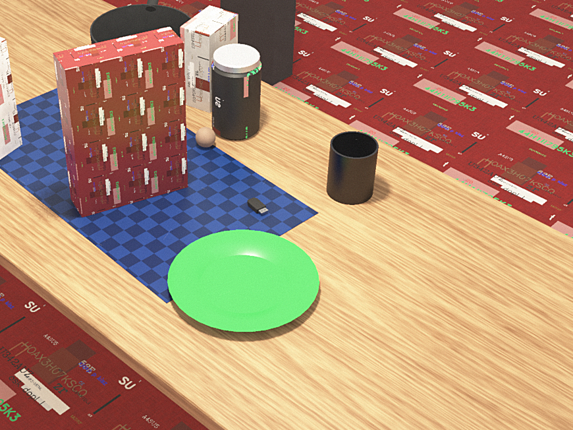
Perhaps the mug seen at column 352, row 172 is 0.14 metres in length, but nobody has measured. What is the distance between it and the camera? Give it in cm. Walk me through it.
Physical size: about 12.4 cm
Edge pixels: (349, 204), (355, 131)
Size in pixels = sqrt((355 - 349)^2 + (204 - 131)^2) = 73 px
Focal length: about 990 px
Distance from the camera = focal length * physical size / size in pixels = 990 * 12.4 / 73 = 168.2 cm
